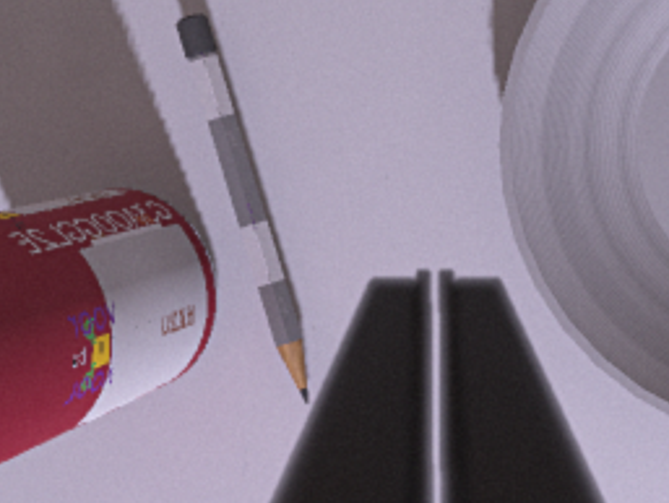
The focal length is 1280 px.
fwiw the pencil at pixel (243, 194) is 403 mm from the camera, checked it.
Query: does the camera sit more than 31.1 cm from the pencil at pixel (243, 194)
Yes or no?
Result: yes
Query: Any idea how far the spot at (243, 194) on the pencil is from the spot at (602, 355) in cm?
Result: approximately 12.4 cm
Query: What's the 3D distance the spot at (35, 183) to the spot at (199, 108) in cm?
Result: approximately 7.1 cm
